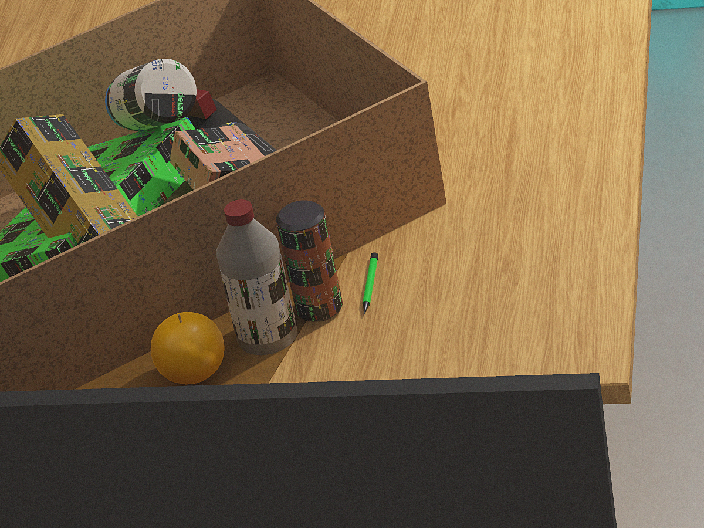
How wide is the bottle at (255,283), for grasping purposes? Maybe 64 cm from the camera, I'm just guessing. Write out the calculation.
Depth ≈ 239.5 cm
Edges: (223, 283), (284, 270)
Span in pixels = √((284 − 223)² + (283 − 270)²) = 62 px
Focal length ≈ 2230 px
Real span = depth × span in pixels / focal length = 239.5 × 62 / 2230 = 6.7 cm
